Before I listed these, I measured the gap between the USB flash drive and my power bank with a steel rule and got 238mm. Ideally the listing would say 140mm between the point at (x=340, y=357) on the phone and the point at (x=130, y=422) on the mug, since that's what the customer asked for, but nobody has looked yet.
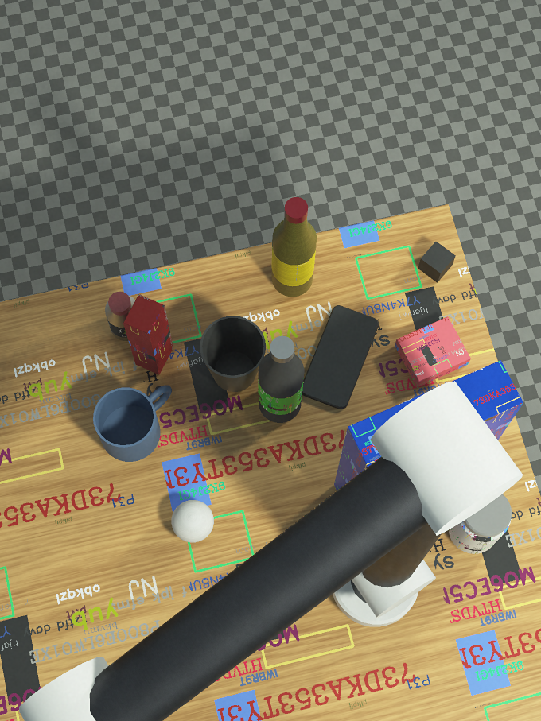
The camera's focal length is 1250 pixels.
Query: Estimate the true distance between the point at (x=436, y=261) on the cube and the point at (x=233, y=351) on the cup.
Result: Roughly 317mm
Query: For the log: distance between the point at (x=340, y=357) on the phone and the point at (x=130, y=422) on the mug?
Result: Roughly 309mm
